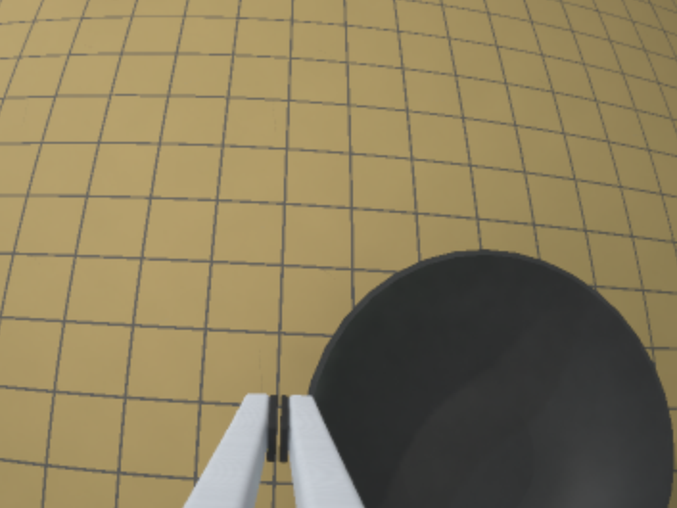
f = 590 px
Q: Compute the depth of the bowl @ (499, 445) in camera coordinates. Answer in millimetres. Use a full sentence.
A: The bowl @ (499, 445) has a depth from the camera of 302 mm.
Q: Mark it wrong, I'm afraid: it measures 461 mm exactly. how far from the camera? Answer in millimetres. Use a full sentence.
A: The depth at the bowl @ (499, 445) is 461 mm.
